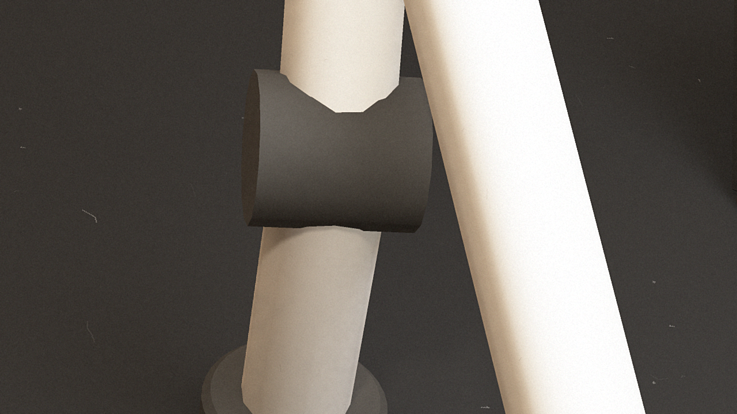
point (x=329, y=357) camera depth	102.5 centimetres
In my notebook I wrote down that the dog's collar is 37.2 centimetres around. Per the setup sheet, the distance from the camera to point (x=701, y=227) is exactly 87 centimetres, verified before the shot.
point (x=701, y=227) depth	87 centimetres
